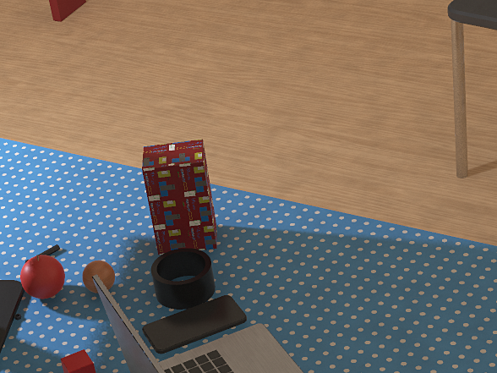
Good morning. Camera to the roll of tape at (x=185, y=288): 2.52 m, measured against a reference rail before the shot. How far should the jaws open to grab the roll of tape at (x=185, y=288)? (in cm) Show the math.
Depth = 252.0 cm (as stated)
Edges: (154, 284), (212, 273)
Size in pixels = sqrt((212 - 154)**2 + (284 - 273)**2) = 59 px
Focal length ~ 1400 px
True size = depth * size in pixels / focal length = 252.0 * 59 / 1400 = 10.6 cm
